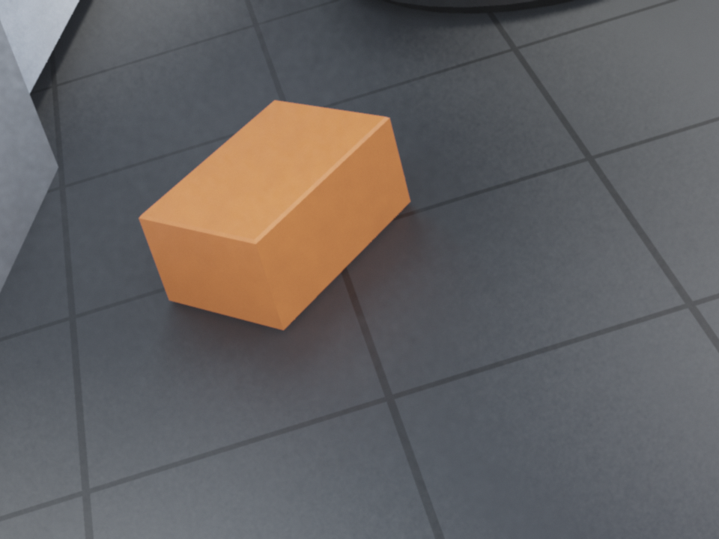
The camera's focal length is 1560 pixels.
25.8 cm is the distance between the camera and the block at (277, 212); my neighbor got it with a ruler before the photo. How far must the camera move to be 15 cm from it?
10.8 cm
